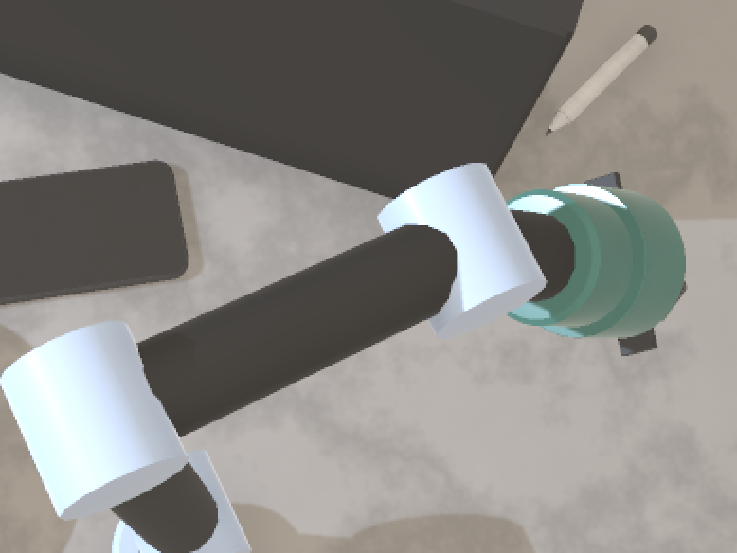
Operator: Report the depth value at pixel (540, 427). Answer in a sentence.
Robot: In camera coordinates, pixel (540, 427) has a depth of 1.33 m.
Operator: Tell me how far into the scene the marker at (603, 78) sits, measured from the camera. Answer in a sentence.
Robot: In camera coordinates, the marker at (603, 78) has a depth of 1.4 m.
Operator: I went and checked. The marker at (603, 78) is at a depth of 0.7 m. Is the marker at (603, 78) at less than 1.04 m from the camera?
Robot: yes
